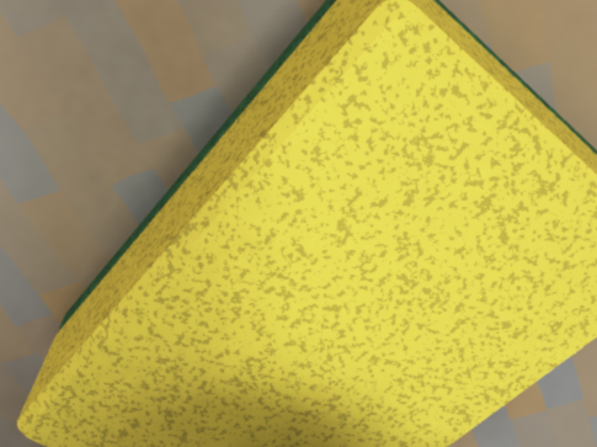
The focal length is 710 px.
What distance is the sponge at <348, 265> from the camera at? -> 10.8 cm
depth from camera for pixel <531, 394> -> 16.7 cm
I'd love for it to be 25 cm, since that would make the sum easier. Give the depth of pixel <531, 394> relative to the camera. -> 16.7 cm
